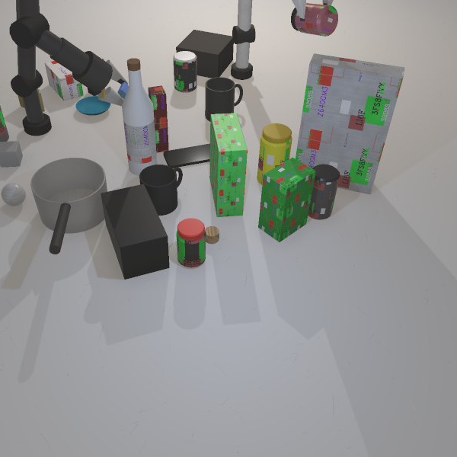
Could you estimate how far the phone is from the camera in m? 1.46 m
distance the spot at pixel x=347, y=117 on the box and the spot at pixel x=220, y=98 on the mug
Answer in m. 0.43 m
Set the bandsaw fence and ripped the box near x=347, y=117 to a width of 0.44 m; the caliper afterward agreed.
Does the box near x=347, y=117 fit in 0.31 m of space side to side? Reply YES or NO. NO
